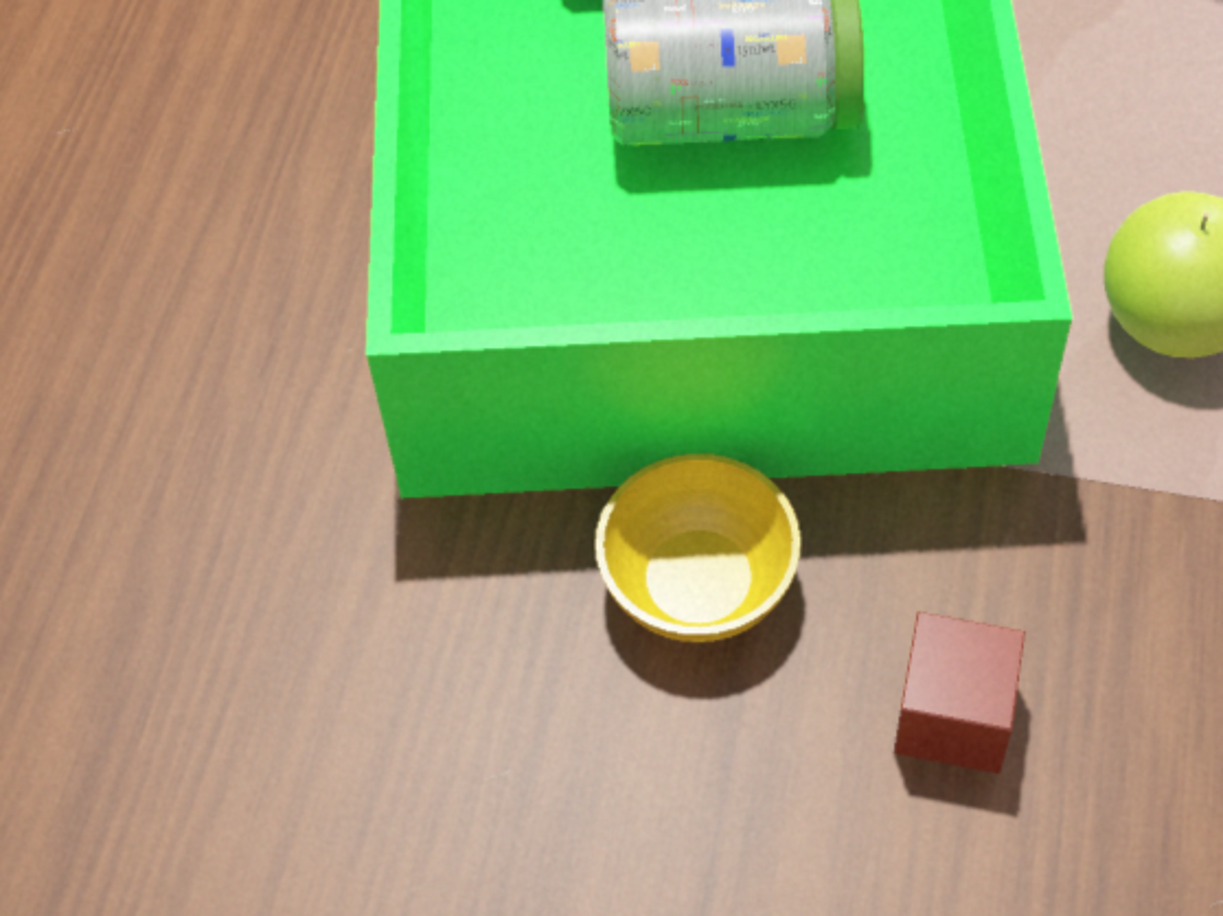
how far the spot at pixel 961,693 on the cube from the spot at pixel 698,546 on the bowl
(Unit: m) 0.15
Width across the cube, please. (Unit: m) 0.044
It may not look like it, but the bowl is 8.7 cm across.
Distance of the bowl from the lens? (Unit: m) 0.98
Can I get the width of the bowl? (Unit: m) 0.087
